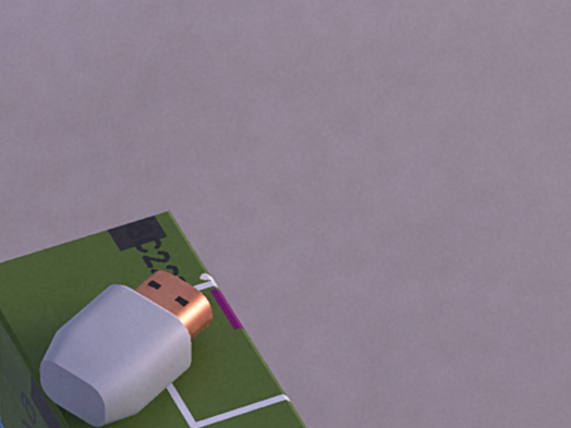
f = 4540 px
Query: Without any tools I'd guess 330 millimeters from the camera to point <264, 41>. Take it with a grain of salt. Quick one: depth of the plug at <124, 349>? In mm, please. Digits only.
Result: 686
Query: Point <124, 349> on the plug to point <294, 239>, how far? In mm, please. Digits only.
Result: 483
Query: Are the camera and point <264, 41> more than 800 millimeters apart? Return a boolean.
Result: true
